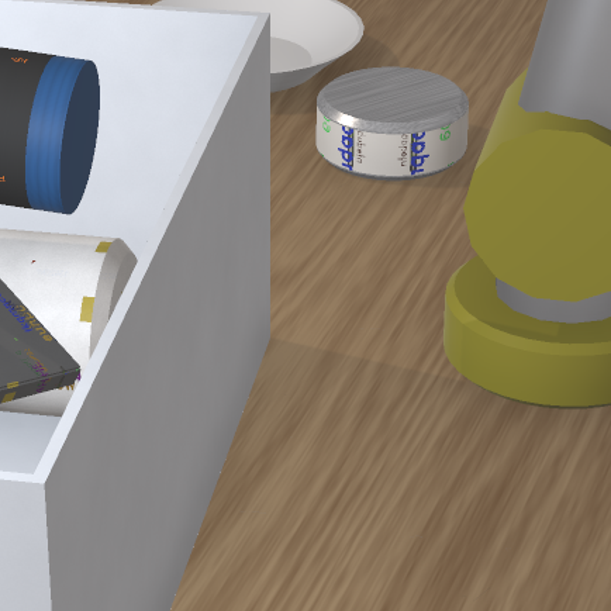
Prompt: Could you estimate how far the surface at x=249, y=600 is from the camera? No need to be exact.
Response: 100 centimeters

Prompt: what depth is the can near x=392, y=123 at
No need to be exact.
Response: 133 centimeters

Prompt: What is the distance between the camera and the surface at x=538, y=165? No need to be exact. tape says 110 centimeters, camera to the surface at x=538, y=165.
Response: 110 centimeters

